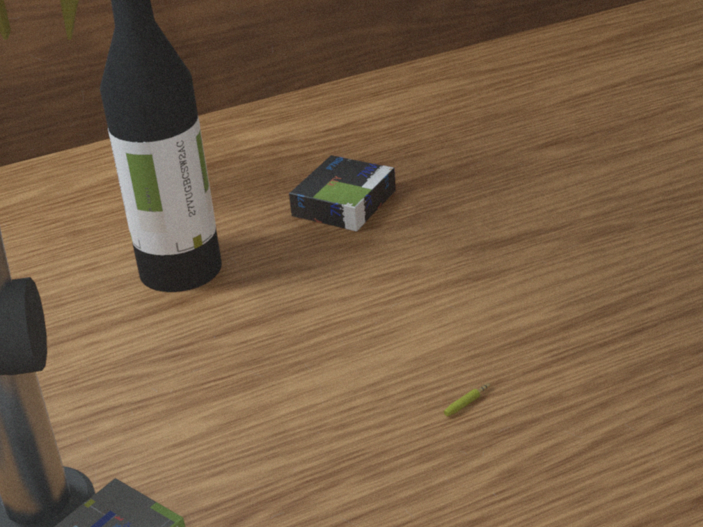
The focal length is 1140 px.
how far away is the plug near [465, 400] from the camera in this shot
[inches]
about 33.7 inches
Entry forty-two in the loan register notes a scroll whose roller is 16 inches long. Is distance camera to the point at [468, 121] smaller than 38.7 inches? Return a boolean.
false
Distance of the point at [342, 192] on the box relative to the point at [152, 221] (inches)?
about 7.8 inches
